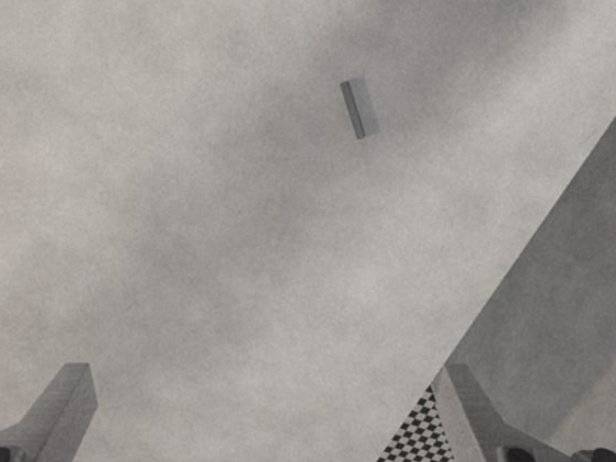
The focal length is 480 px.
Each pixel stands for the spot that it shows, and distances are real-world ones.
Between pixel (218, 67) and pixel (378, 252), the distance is 8 inches.
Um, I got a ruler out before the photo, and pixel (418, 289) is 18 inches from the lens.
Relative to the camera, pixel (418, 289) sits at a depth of 18 inches.
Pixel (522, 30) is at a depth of 14.2 inches.
